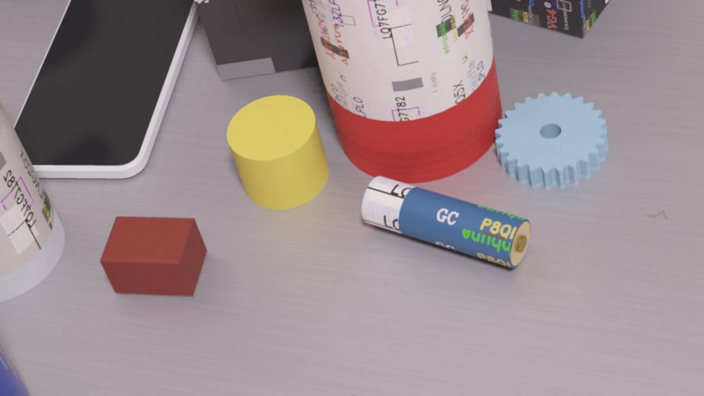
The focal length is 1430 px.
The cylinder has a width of 3.9 cm.
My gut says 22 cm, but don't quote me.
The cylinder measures 3.9 cm across.
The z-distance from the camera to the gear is 61.9 cm.
